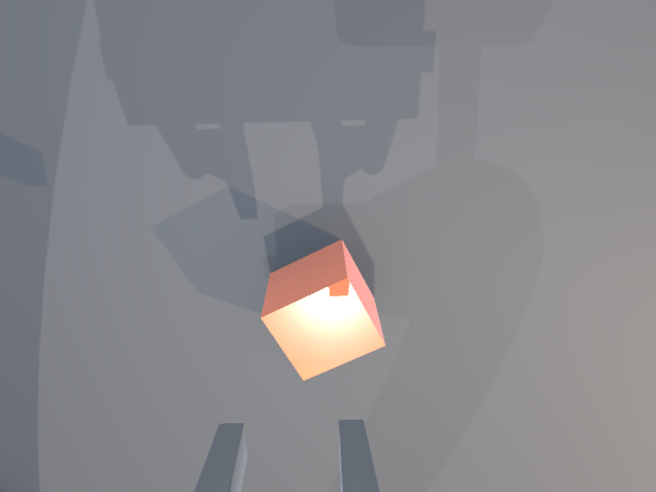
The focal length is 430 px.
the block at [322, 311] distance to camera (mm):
162
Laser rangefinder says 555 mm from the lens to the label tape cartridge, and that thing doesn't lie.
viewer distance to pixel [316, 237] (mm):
189
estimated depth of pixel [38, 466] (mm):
241
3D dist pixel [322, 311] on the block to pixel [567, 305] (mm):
126
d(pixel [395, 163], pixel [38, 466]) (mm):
254
